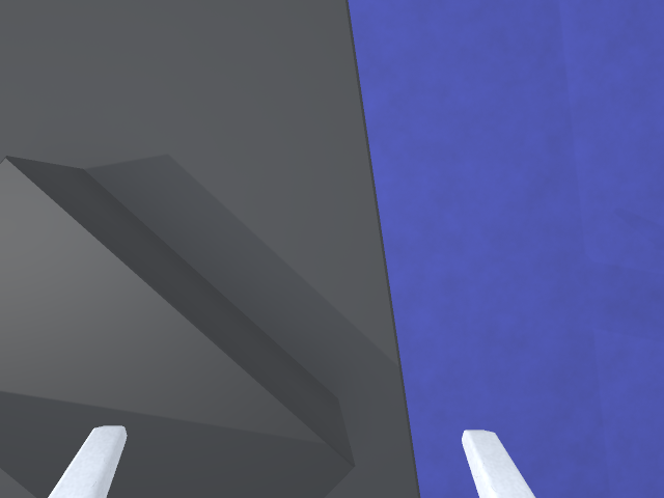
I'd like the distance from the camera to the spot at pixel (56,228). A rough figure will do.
20 centimeters
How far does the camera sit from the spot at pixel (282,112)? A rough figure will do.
28 centimeters
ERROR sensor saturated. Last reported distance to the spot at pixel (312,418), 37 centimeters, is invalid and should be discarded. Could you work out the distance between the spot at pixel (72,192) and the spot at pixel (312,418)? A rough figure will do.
16 centimeters
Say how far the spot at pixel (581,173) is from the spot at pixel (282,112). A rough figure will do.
102 centimeters
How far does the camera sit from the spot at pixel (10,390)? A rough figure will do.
20 centimeters
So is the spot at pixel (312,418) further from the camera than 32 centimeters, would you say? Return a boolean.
false
